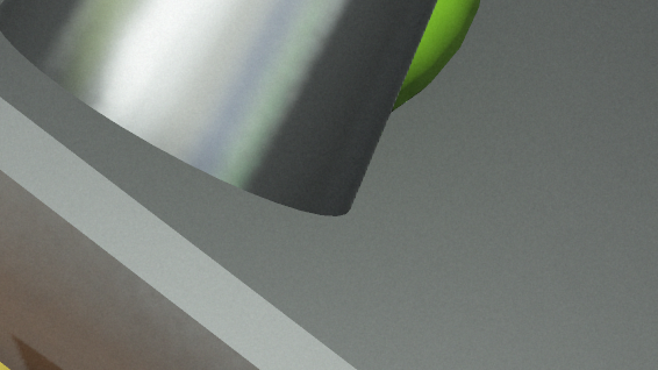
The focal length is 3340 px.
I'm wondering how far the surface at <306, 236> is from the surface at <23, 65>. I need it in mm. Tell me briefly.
Straight line: 70 mm.

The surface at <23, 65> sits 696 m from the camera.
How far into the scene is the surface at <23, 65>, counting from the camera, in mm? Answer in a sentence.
It looks closer to 696 mm, so I'd double-check that 696 m.

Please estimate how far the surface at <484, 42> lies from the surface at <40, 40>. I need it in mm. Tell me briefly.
roughly 147 mm

